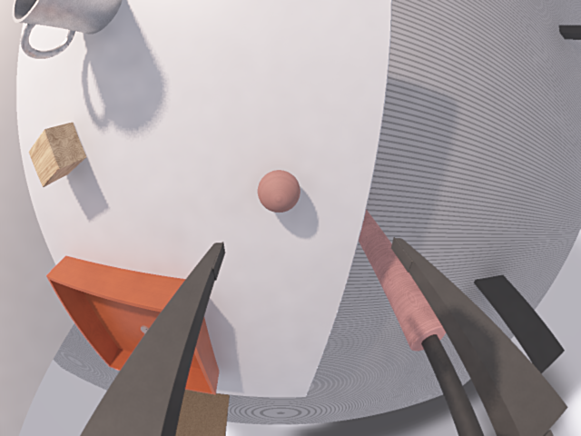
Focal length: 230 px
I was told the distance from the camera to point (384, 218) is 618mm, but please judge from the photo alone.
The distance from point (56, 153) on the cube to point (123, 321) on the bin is 340mm.
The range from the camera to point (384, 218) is 1112mm.
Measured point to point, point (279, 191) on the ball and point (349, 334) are 1686mm apart.
